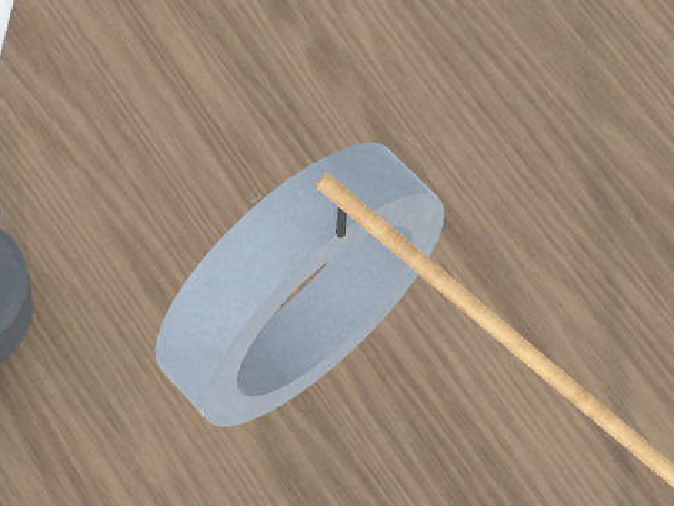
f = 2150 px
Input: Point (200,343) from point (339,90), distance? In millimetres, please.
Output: 398 millimetres
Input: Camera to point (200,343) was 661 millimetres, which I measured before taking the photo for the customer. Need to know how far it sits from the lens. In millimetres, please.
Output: 661 millimetres
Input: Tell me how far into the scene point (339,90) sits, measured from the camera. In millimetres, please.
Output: 1042 millimetres
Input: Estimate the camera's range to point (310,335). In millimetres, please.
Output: 733 millimetres
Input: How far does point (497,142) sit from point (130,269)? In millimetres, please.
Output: 187 millimetres
